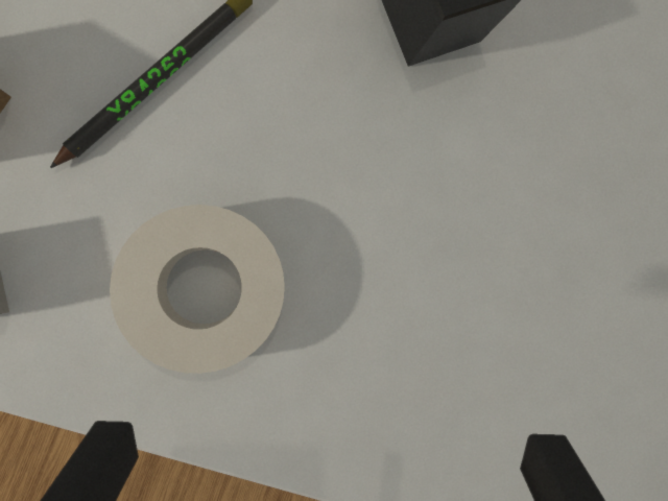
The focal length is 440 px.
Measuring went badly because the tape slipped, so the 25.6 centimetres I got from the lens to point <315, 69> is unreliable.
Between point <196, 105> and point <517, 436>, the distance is 21.6 centimetres.
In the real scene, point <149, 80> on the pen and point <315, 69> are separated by 7.3 centimetres, point to point.
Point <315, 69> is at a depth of 20.5 centimetres.
